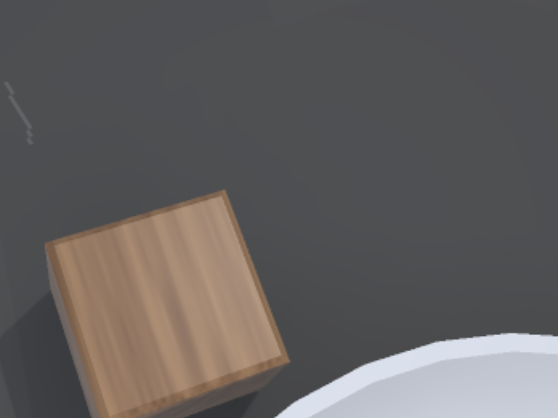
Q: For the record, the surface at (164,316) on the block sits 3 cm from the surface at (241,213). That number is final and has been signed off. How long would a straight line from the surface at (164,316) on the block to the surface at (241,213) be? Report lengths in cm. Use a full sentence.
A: The vector from the surface at (164,316) on the block to the surface at (241,213) has a length of 3 centimeters.
